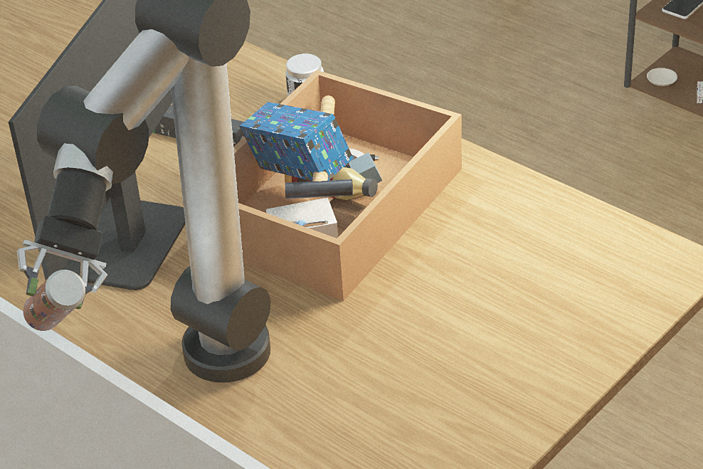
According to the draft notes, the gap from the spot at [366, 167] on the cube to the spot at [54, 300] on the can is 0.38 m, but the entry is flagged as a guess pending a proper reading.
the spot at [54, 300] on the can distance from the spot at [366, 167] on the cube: 0.84 m
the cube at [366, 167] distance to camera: 2.74 m
